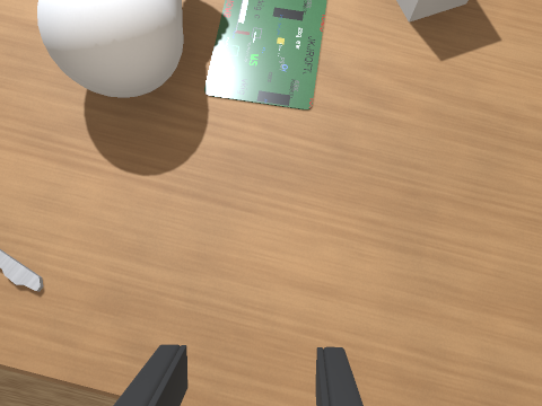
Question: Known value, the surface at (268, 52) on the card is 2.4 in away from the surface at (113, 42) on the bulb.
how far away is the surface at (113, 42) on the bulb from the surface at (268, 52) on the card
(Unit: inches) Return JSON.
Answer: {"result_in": 2.4}

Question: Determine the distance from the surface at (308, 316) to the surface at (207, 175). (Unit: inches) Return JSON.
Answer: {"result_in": 2.4}

